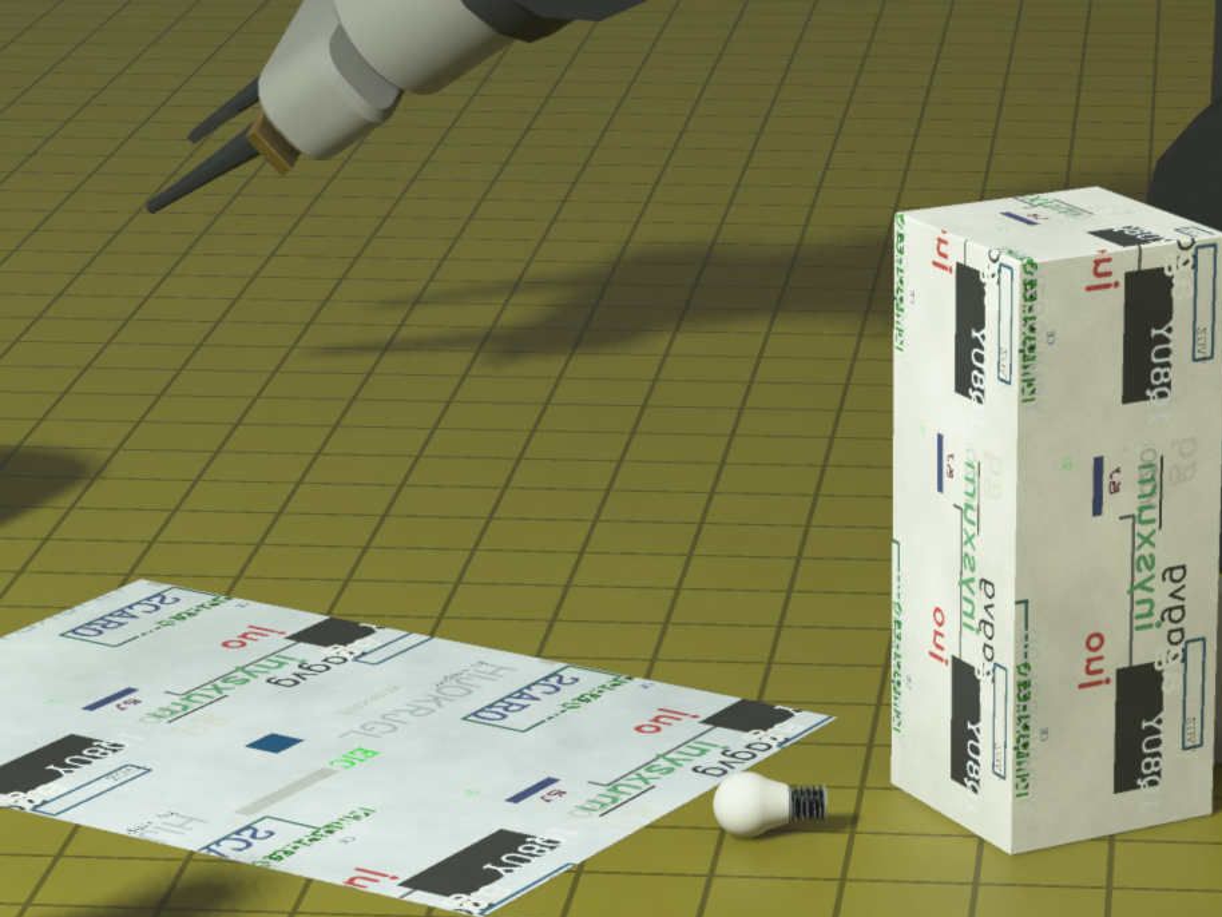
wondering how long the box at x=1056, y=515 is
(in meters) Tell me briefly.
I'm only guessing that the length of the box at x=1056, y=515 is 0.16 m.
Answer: It comes to about 0.2 m.
